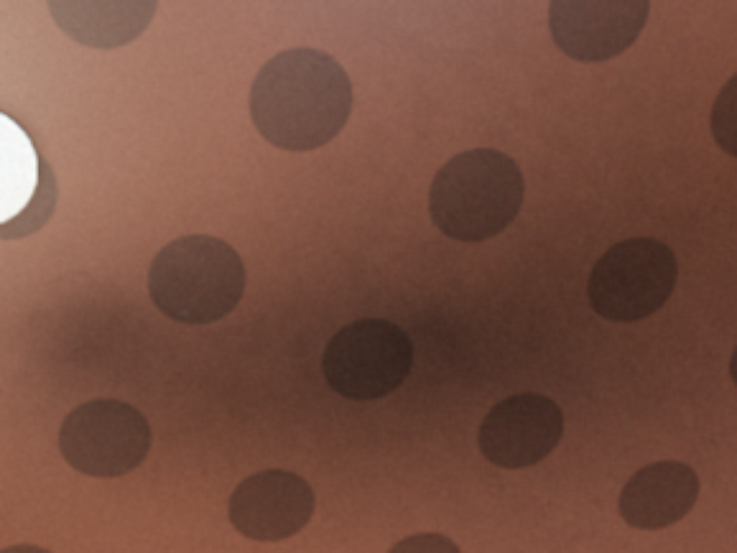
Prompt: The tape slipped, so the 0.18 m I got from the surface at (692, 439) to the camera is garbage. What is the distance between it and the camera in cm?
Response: 23.6 centimetres

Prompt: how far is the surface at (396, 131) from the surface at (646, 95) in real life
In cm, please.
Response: 5.2 centimetres

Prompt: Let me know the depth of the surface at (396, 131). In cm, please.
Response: 18.6 centimetres

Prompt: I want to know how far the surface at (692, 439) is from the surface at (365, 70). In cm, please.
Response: 12.5 centimetres

